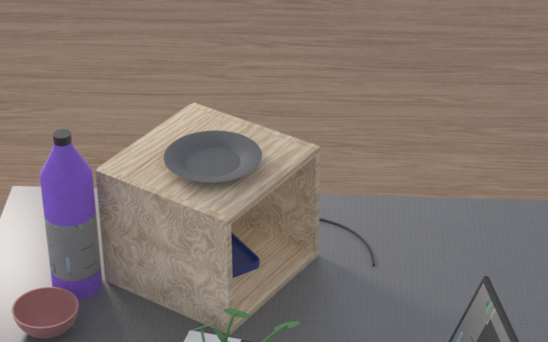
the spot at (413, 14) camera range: 536 cm
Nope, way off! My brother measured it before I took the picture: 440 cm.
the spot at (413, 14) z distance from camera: 440 cm
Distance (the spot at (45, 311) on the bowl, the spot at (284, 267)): 35 cm
